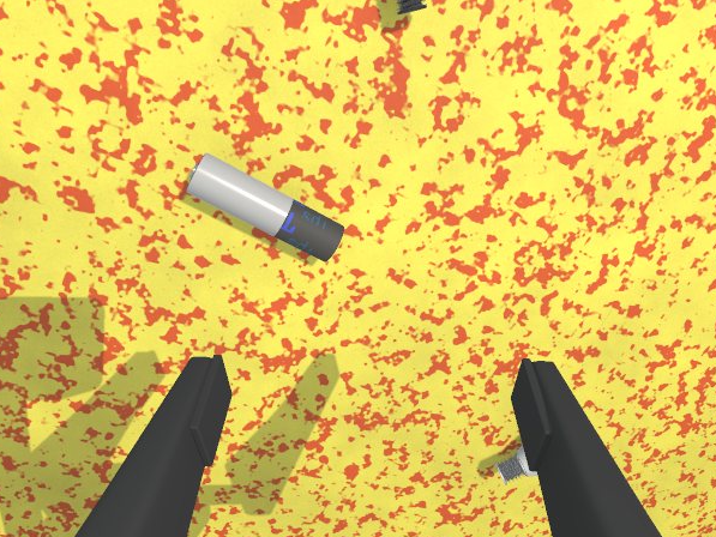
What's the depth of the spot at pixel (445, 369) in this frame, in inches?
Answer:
10.4 inches.
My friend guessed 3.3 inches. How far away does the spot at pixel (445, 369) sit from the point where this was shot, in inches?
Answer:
10.4 inches.
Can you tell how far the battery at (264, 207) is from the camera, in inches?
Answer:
7.9 inches.
